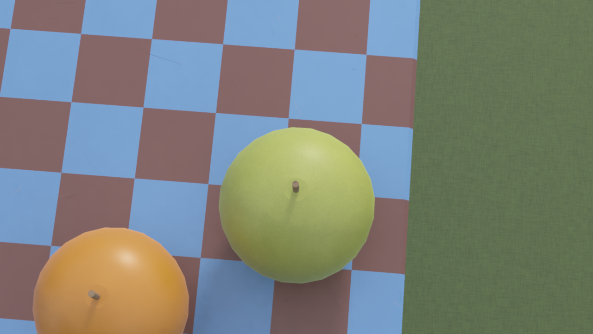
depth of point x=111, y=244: 38.6 centimetres
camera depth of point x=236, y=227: 39 centimetres
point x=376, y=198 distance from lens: 44.1 centimetres
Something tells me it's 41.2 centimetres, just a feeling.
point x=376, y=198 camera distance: 44.1 centimetres
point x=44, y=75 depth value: 45.6 centimetres
